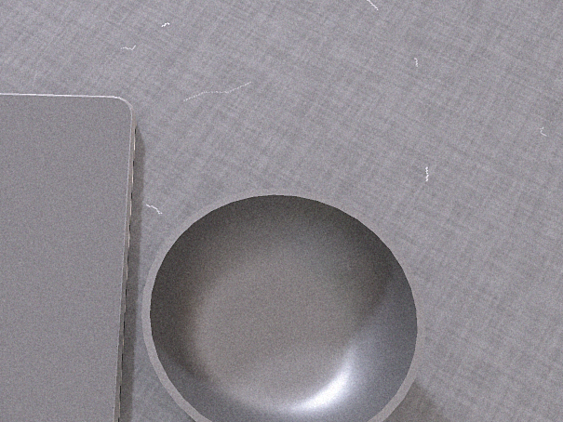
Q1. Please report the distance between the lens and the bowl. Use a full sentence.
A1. The camera sees the bowl at a depth of 330 mm.

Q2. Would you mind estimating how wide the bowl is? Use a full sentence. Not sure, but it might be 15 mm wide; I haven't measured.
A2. The bowl has a width of 101 mm.

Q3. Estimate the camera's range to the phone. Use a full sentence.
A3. Measured from the camera, the phone is 333 mm away.

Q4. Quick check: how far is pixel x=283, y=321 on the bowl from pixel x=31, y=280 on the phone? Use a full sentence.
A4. The distance from pixel x=283, y=321 on the bowl to pixel x=31, y=280 on the phone is 100 mm.

